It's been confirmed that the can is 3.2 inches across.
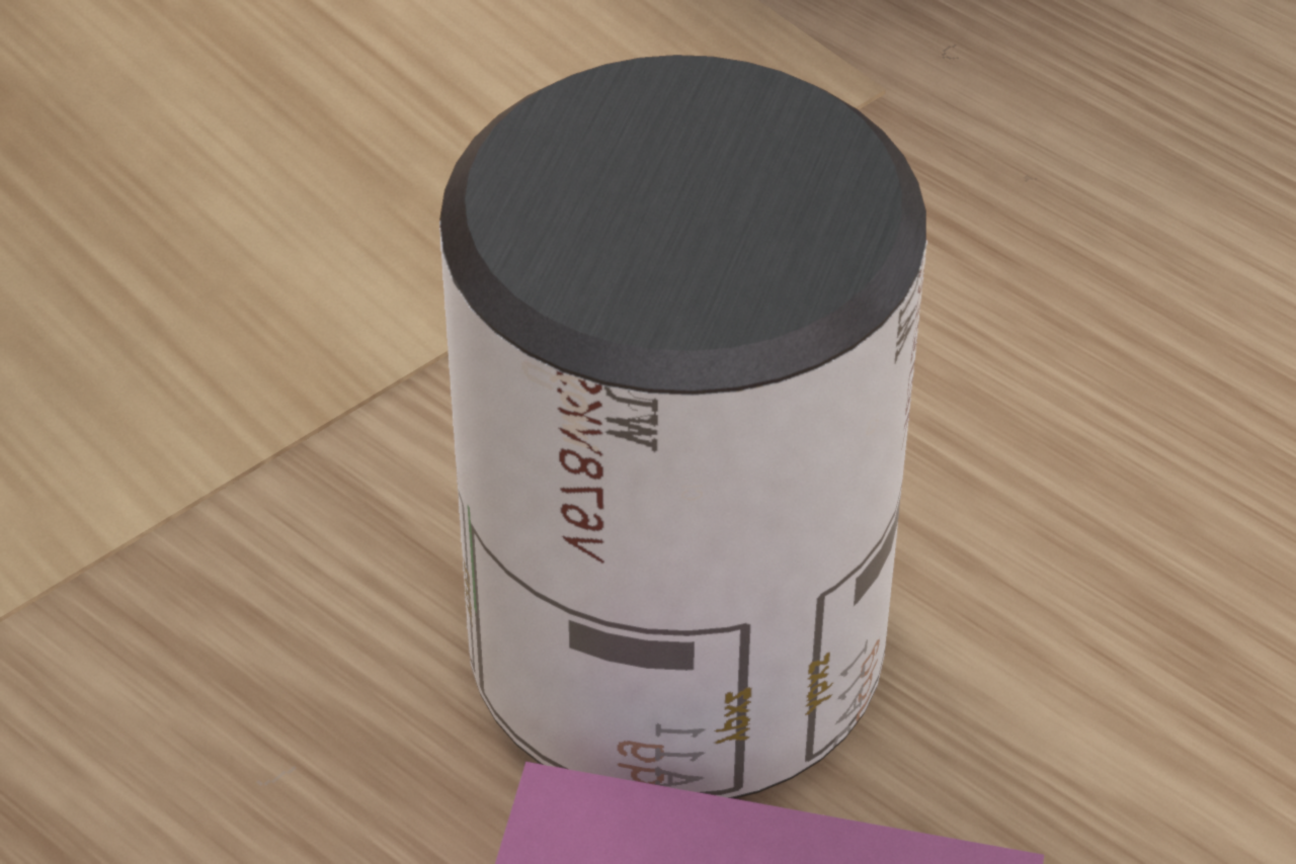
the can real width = 3.2 inches
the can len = 5.4 inches
